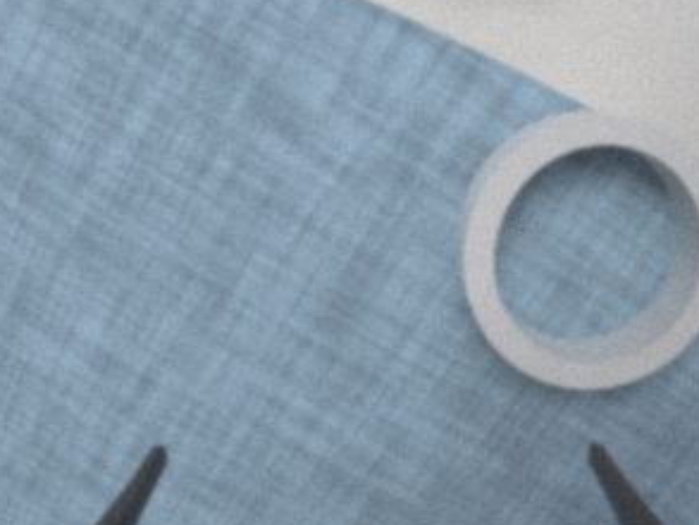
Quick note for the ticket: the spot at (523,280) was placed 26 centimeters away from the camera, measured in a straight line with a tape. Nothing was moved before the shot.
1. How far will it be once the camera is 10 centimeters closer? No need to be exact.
16 centimeters
